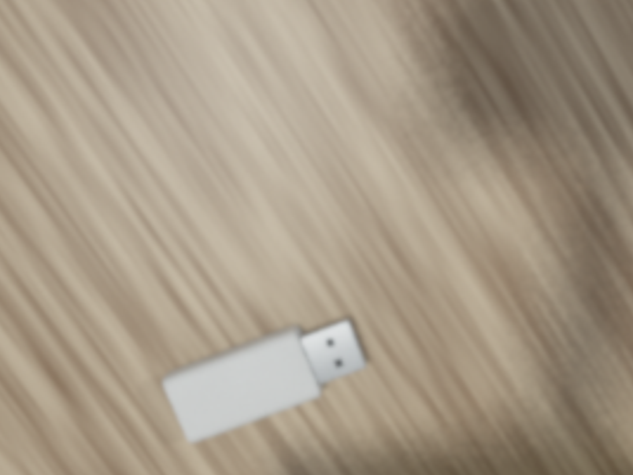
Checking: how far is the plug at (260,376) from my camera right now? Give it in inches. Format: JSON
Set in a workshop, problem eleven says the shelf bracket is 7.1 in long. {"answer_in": 8.6}
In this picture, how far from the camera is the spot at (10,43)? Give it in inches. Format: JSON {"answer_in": 8.6}
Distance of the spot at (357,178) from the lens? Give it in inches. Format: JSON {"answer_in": 8.7}
